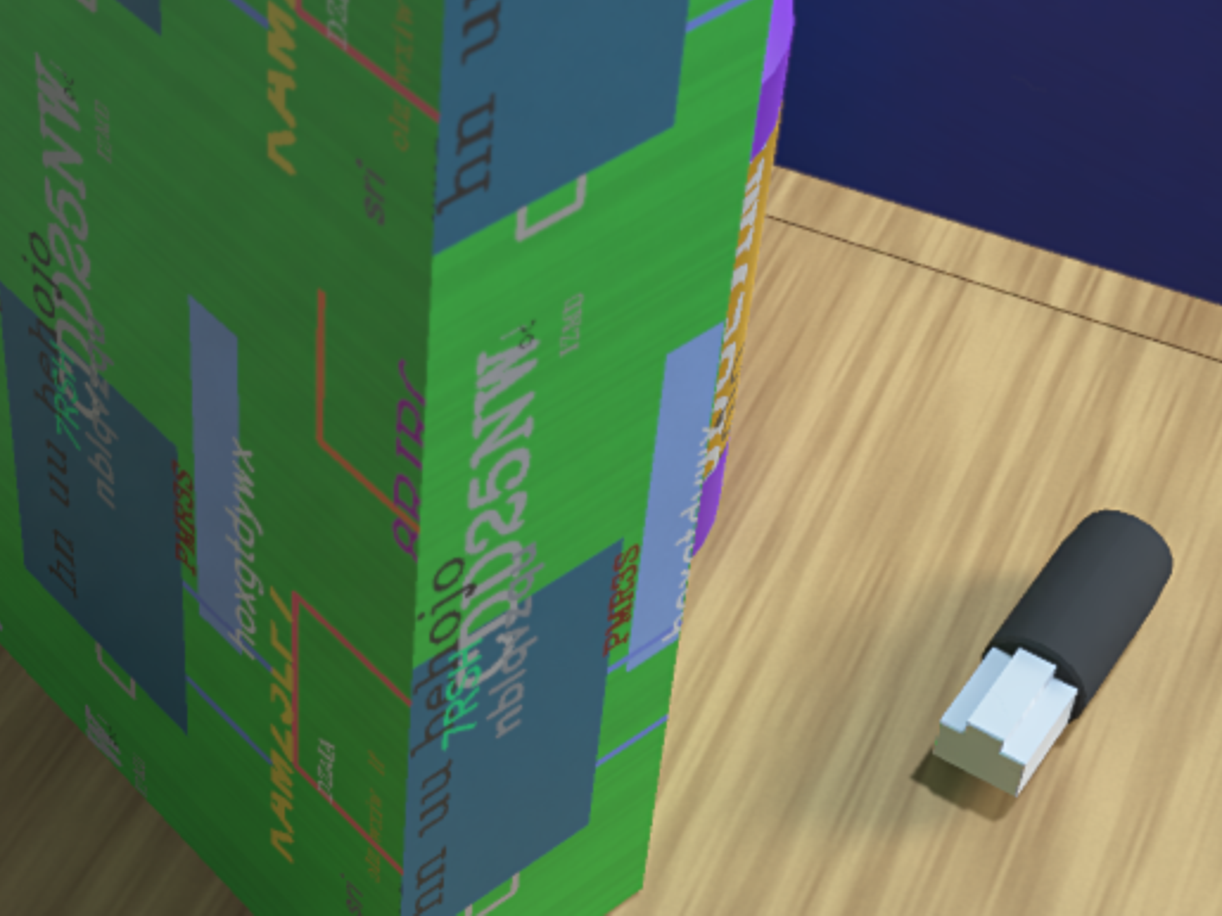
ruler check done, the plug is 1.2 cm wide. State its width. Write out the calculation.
Physical size ≈ 1.2 cm (from the question)
There's nothing to calculate: the width is 1.2 cm.
